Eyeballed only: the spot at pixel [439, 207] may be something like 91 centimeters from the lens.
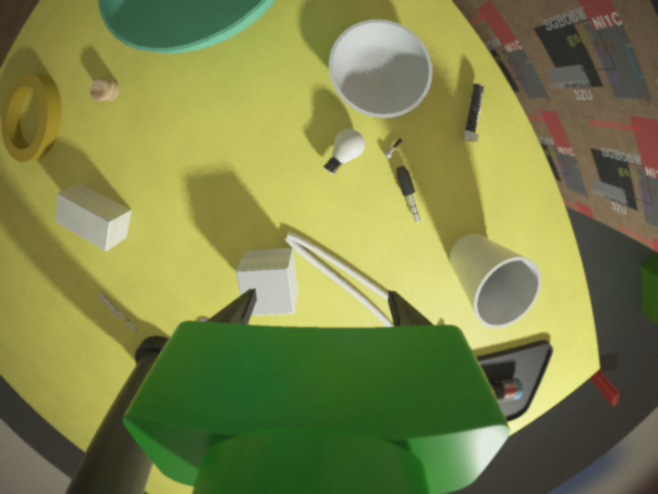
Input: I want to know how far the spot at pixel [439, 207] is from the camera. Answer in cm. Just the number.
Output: 29.5
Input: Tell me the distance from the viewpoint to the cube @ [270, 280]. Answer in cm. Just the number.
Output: 26.7
